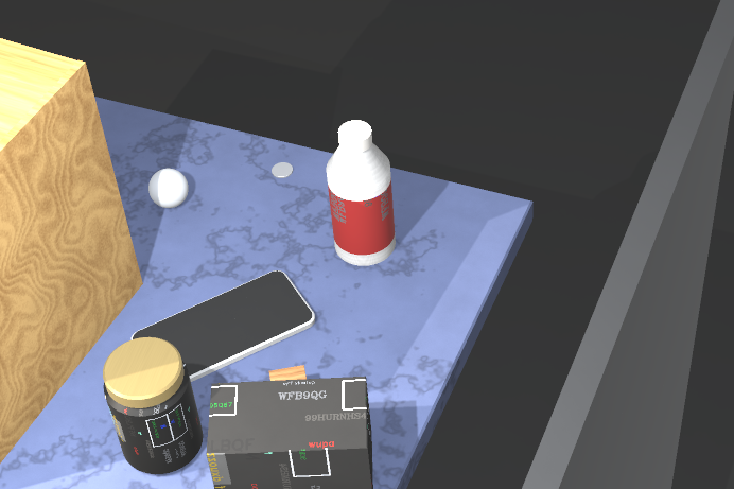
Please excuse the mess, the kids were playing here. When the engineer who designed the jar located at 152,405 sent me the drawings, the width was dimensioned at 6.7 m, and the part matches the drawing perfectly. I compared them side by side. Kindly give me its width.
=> I think there's been a mix-up: it looks like 6.7 cm, not 6.7 m.
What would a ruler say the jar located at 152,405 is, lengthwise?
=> ~11.8 cm.
